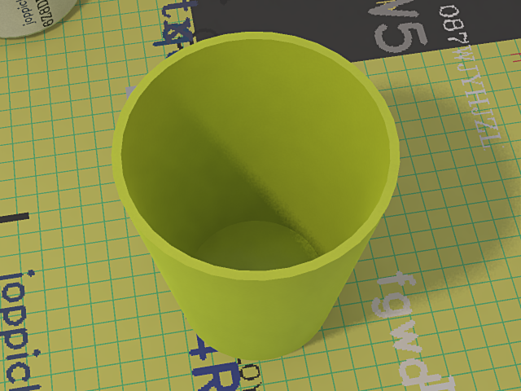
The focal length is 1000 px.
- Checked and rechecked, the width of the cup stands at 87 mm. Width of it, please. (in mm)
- 87 mm
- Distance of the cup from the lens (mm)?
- 394 mm
